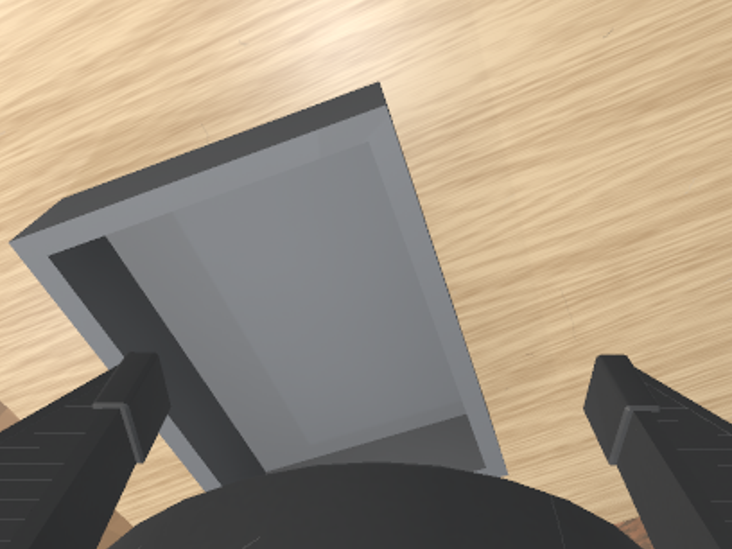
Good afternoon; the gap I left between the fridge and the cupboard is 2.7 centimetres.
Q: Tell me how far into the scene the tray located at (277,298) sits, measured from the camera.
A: 19 centimetres
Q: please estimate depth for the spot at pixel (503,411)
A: 22 centimetres
